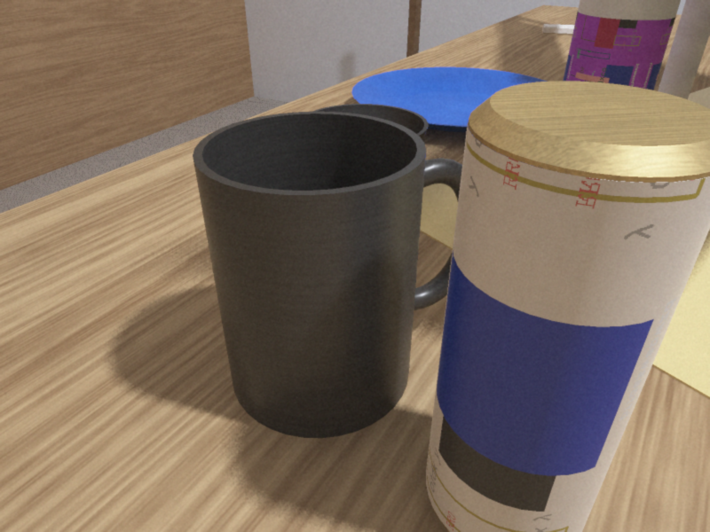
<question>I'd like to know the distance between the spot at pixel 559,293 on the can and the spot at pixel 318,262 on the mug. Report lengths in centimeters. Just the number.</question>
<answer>7.5</answer>
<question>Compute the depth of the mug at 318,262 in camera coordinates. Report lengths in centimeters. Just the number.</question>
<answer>15.9</answer>
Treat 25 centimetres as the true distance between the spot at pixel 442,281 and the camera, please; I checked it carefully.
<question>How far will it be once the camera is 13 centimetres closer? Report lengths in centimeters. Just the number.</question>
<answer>12</answer>
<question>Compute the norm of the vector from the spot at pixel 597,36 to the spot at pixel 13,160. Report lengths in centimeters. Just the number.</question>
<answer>293.1</answer>
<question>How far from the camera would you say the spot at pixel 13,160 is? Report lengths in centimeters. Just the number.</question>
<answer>260.3</answer>
